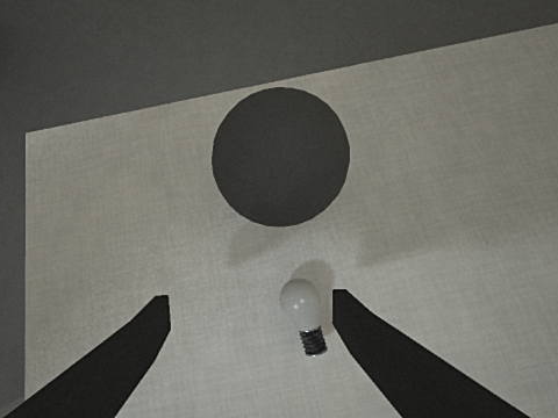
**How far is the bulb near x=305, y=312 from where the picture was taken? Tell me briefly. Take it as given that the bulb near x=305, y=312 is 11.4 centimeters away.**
No need to estimate: it's 11.4 centimeters.

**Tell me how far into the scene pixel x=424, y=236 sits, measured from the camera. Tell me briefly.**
14.6 centimeters from the camera.

